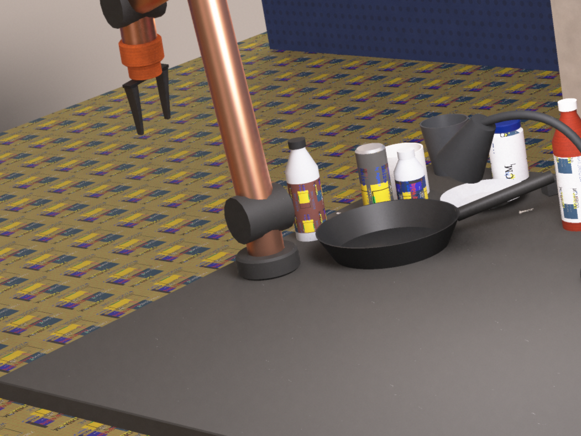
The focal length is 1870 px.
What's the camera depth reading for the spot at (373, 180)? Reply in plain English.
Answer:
Relative to the camera, the spot at (373, 180) sits at a depth of 318 centimeters.
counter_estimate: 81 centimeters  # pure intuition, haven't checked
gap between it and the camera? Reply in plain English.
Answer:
The depth of the spot at (373, 180) is 318 centimeters.
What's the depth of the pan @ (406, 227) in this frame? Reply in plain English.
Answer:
Measured from the camera, the pan @ (406, 227) is 316 centimeters away.
